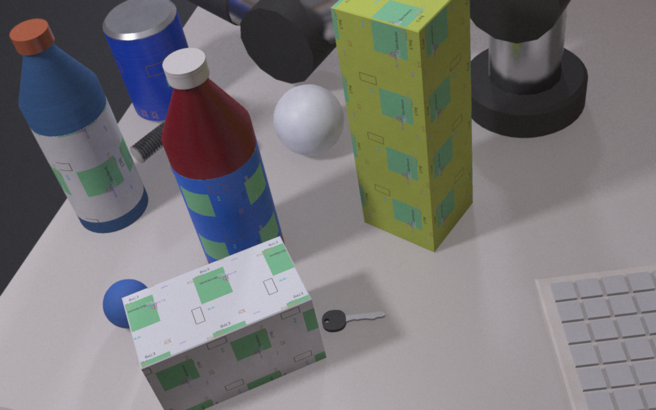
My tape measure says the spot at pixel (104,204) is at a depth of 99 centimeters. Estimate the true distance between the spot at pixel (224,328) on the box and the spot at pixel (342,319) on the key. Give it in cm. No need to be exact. 16 centimeters
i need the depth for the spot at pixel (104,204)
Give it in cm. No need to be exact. 99 centimeters
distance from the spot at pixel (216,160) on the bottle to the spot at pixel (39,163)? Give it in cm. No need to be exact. 203 centimeters
